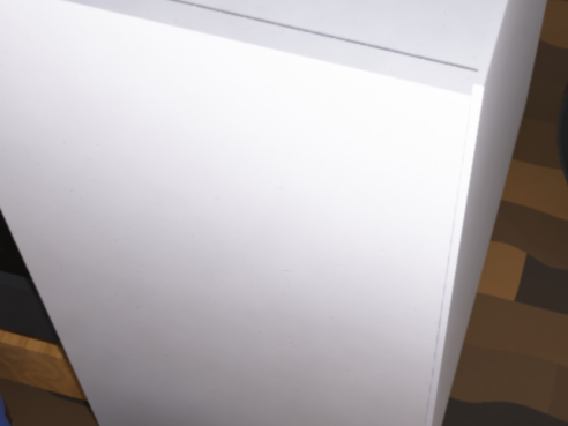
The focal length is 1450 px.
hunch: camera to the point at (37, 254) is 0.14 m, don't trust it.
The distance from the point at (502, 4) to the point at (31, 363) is 0.581 m.
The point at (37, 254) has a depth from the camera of 0.793 m.
